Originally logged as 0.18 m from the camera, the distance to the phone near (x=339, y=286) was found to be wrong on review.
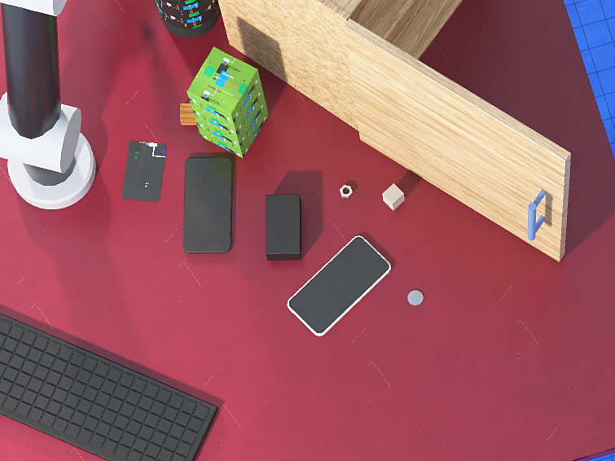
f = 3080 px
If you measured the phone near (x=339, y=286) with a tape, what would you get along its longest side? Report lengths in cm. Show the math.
Depth ~ 433.3 cm
Edges: (302, 321), (375, 250)
Size in pixels = sqrt((375 - 302)**2 + (321 - 250)**2) = 102 px
Physical size = depth * size in pixels / focal length = 433.3 * 102 / 3080 = 14.3 cm
